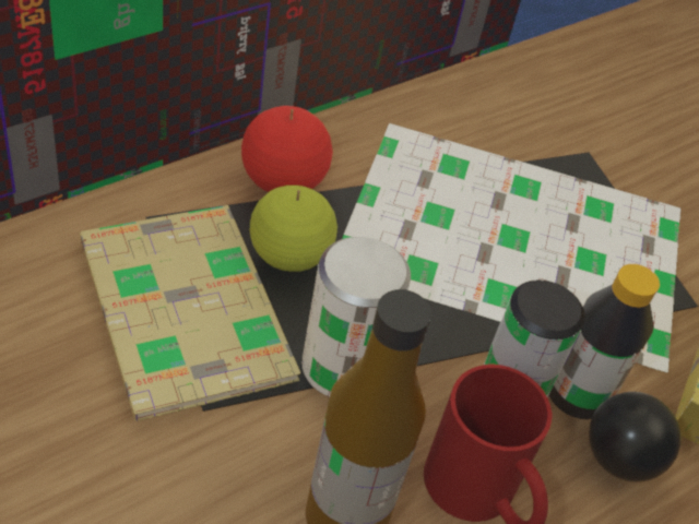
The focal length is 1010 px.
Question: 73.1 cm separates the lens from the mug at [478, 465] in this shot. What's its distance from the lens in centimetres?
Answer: The camera sees the mug at [478, 465] at a depth of 73.1 cm.

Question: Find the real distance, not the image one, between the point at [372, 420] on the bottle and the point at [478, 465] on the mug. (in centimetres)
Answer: As the crow flies, the point at [372, 420] on the bottle to the point at [478, 465] on the mug is 13.1 cm.

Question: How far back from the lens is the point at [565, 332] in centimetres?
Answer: The camera is separated from the point at [565, 332] by 74.1 cm.

